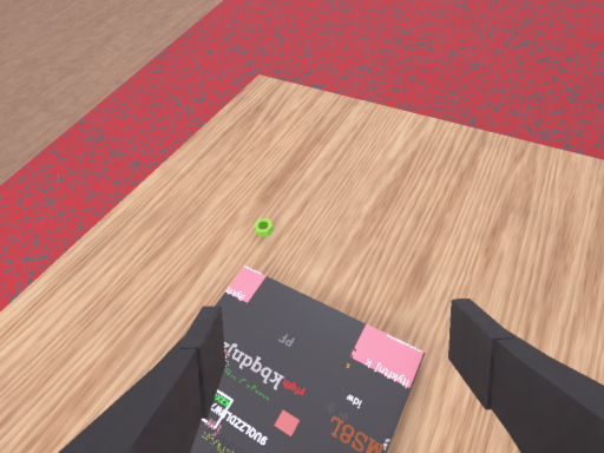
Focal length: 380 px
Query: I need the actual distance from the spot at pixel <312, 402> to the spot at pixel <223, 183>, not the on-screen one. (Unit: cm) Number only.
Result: 21
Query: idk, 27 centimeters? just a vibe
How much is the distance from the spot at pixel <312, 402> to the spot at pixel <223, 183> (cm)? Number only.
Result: 21
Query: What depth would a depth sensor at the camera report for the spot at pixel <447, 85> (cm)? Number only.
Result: 41
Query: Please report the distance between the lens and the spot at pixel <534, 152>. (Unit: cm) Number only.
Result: 33
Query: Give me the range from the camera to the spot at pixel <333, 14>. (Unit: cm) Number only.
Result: 54
